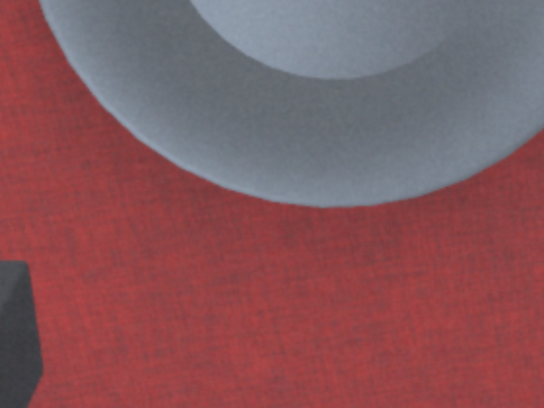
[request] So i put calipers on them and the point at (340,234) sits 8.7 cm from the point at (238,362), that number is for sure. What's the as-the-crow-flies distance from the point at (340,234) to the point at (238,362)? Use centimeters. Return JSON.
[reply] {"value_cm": 8.7}
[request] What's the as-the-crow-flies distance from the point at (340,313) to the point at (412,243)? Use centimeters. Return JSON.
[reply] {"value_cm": 5.1}
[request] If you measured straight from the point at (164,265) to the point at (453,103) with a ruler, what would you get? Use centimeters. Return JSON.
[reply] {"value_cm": 15.8}
